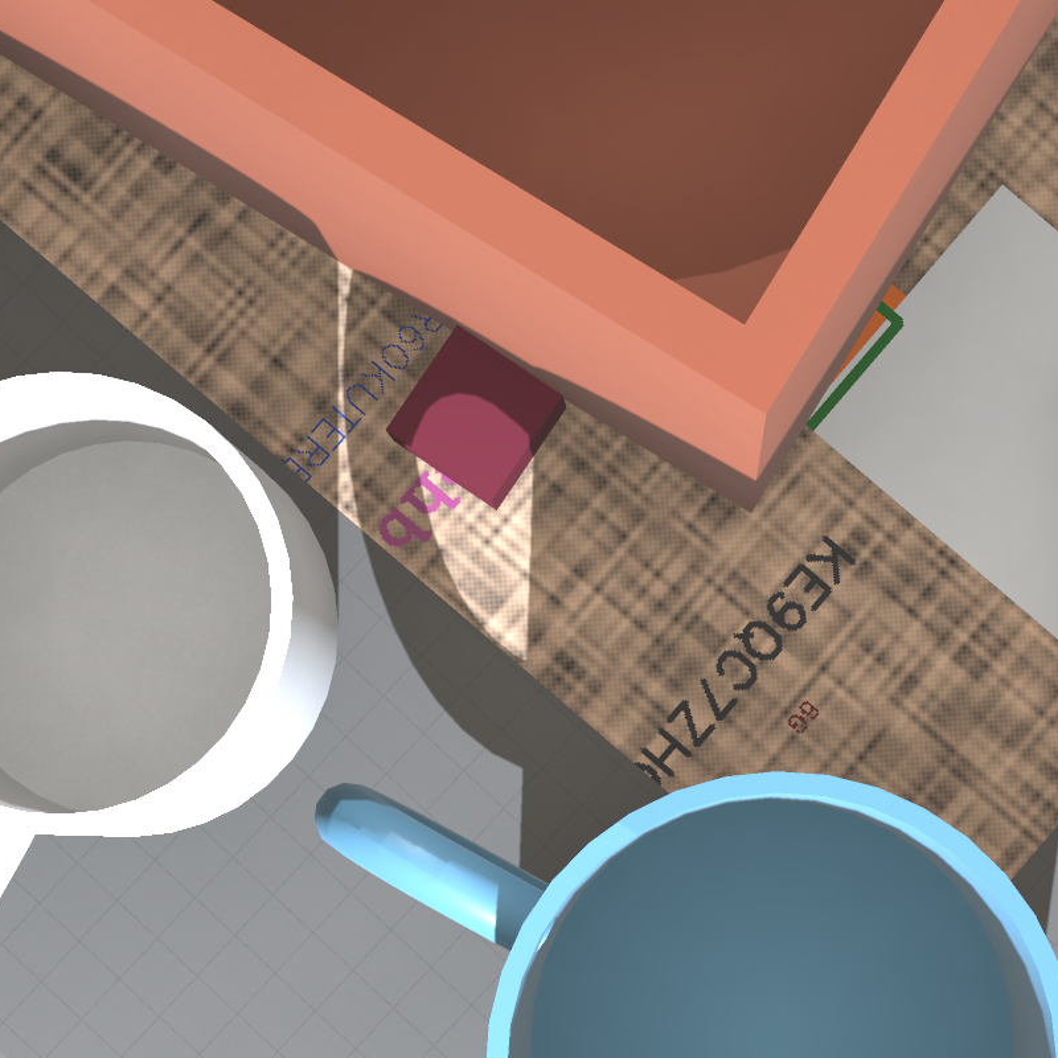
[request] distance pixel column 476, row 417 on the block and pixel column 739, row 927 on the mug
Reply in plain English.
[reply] Straight-line distance, pixel column 476, row 417 on the block to pixel column 739, row 927 on the mug: 9 centimeters.
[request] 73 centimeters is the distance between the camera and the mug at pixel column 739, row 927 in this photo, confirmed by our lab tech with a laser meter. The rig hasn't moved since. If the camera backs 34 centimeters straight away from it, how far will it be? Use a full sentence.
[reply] It works out to 107 centimeters.
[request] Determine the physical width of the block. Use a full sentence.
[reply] The width across the block works out to 2 centimeters.
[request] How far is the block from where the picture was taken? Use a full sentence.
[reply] The depth of the block is 72 centimeters.
